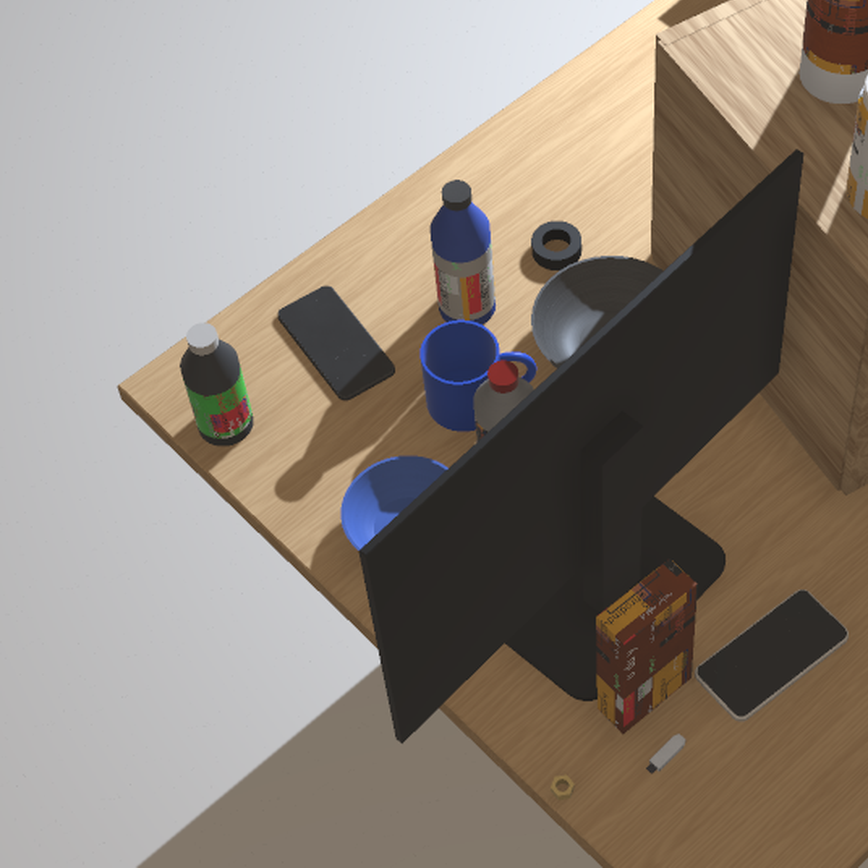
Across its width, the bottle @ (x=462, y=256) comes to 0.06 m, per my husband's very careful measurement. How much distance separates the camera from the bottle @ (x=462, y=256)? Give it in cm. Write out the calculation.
True span ≈ 6.0 cm (your figure)
Opposite edges: (433, 255), (492, 250)
Apparent span = √((492 - 433)² + (255 - 250)²) = 59 px
Focal length ≈ 2070 px
Depth = focal length × true span / apparent span = 2070 × 6.0 / 59 = 210.5 cm
